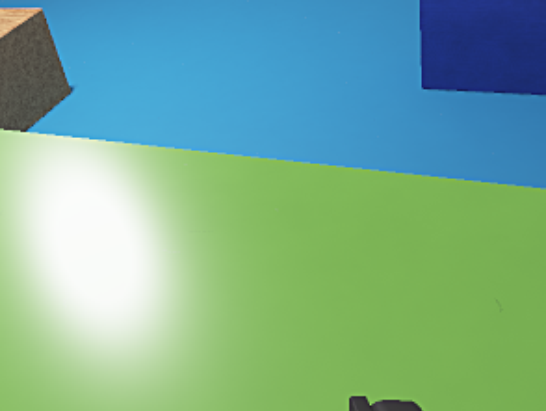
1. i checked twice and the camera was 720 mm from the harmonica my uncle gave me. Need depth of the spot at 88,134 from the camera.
~2137 mm
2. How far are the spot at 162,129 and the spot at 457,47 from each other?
~863 mm
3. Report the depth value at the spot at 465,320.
~400 mm
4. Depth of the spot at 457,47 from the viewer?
~1931 mm
